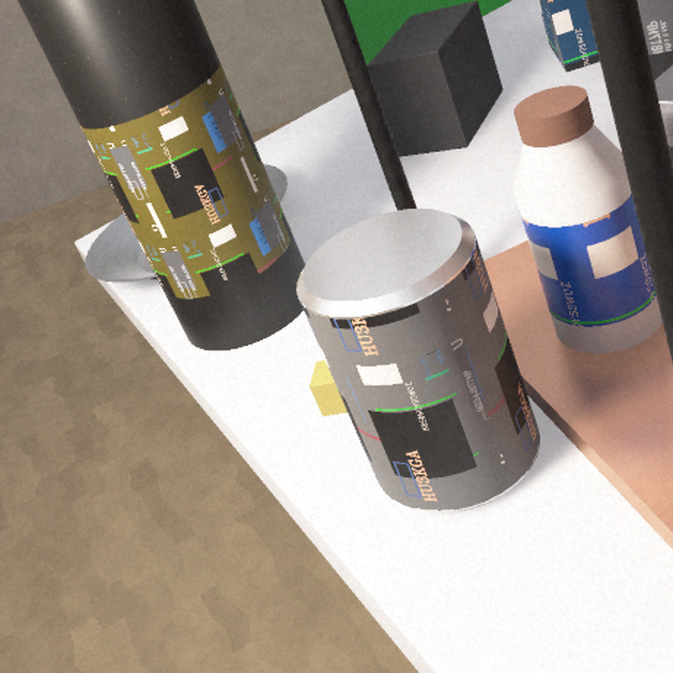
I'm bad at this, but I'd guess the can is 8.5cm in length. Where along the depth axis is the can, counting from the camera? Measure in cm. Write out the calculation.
Physical size: about 12.6 cm
Edge pixels: (370, 218), (467, 508)
Size in pixels = sqrt((467 - 370)^2 + (508 - 218)^2) = 306 px
Focal length: about 970 px
Distance from the camera = focal length * physical size / size in pixels = 970 * 12.6 / 306 = 39.9 cm
